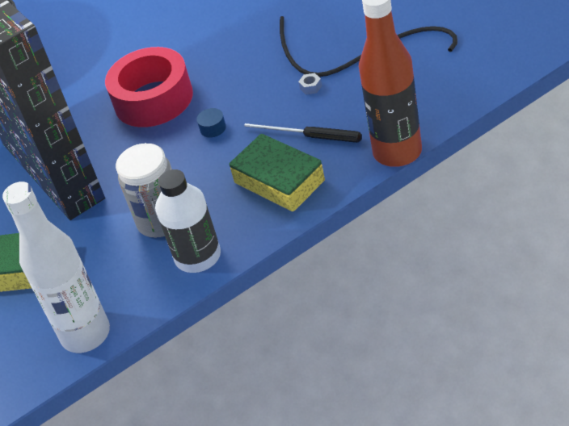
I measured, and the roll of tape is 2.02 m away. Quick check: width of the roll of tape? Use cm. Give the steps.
Distance from the camera = 202.0 cm (from the question)
Endpoints: (112, 100), (187, 73)
Size in pixels = sqrt((187 - 112)^2 + (100 - 73)^2) = 80 px
Focal length: about 1090 px
Real size = distance from the camera * size in pixels / focal length = 202.0 * 80 / 1090 = 14.8 cm
